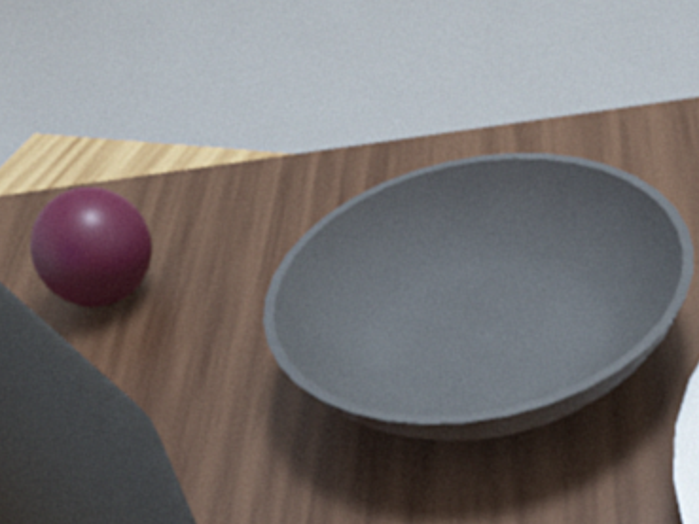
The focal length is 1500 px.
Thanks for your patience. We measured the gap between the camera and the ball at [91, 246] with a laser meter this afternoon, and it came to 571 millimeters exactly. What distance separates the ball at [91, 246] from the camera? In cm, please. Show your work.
Depth = 57.1 cm (from the question)
There's nothing to calculate: the depth is 57.1 cm.
